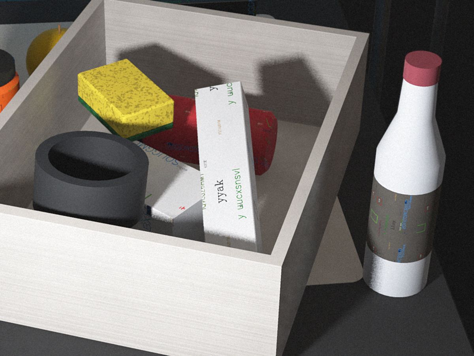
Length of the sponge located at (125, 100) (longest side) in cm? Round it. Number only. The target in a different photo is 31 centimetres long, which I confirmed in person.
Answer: 10
